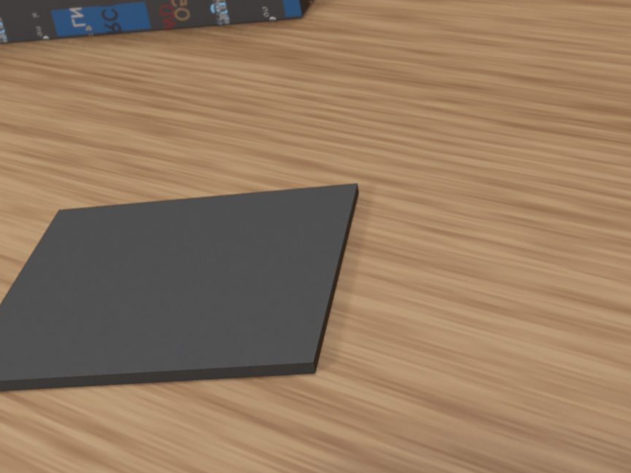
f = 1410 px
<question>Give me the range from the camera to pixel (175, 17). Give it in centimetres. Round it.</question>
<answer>52 centimeters</answer>
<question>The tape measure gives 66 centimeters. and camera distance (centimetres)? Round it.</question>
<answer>66 centimeters</answer>
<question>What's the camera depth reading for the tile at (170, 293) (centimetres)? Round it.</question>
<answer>43 centimeters</answer>
